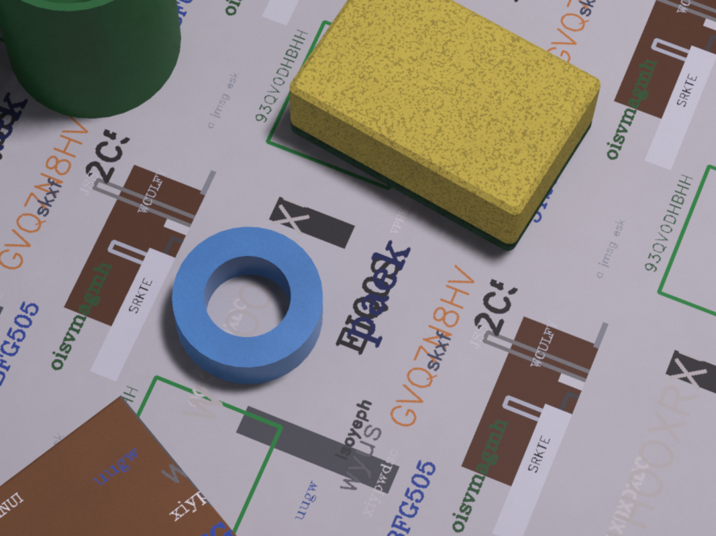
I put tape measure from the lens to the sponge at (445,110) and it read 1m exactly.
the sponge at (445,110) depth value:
1m
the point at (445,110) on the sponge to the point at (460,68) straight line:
0.021m
